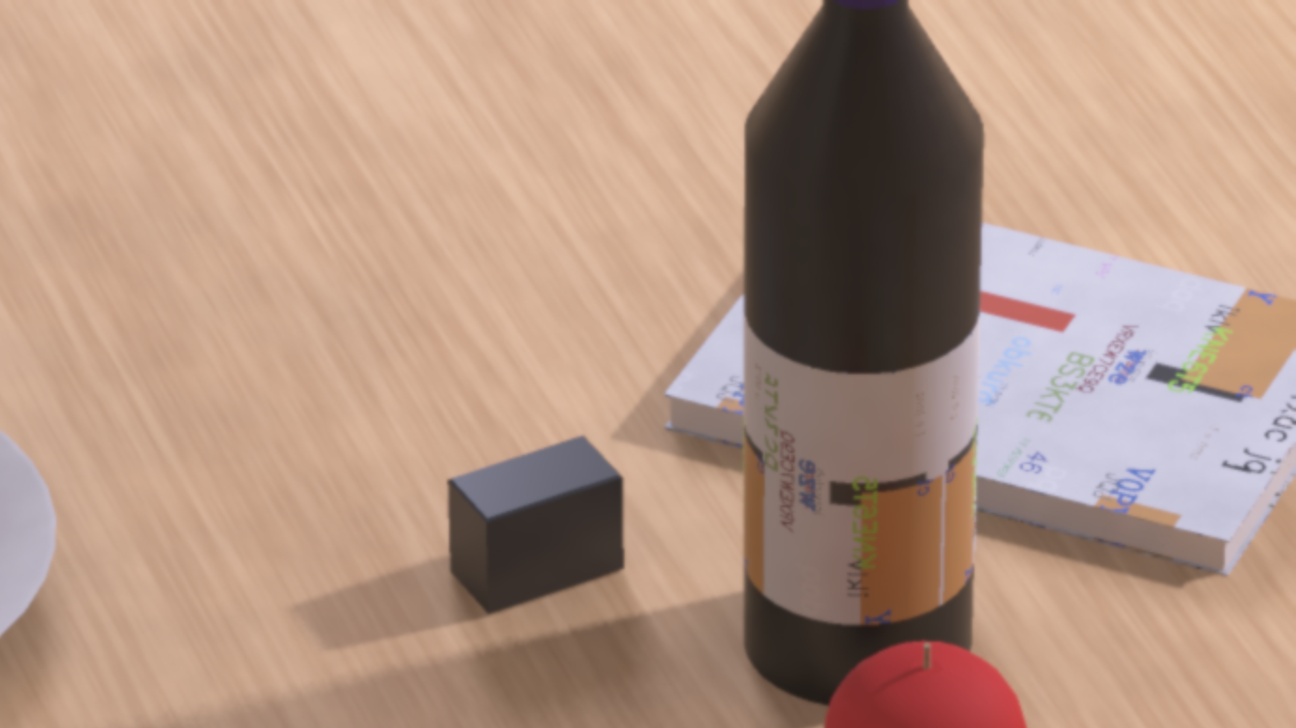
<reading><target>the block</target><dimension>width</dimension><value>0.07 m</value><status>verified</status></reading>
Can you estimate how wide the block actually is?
0.07 m.
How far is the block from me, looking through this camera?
2.93 m.
